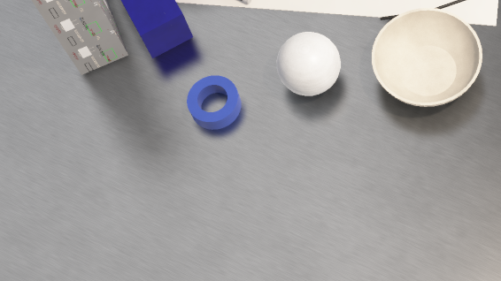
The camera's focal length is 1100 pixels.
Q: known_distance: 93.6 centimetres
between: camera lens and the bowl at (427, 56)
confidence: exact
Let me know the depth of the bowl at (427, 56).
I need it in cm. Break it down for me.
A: Depth = 93.6 cm (from the question)
No estimate is needed, so the answer is 93.6 cm.
